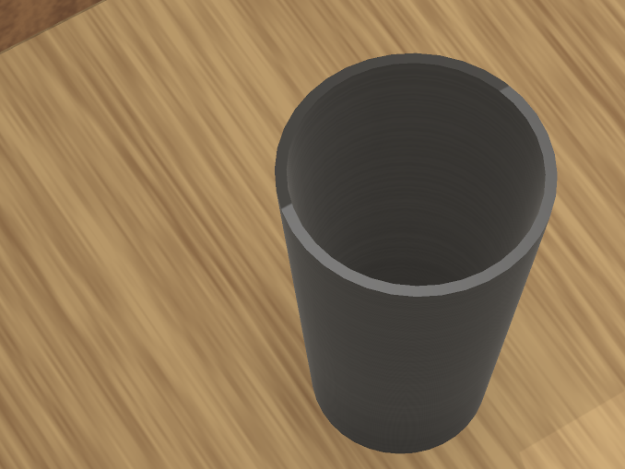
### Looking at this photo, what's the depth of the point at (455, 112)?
76.8 centimeters

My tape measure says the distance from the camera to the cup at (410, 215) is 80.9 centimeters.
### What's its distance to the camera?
80.9 centimeters

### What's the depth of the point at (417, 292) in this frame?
72.1 centimeters

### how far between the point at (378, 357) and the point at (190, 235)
11.5 centimeters

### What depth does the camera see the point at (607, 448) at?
82.6 centimeters

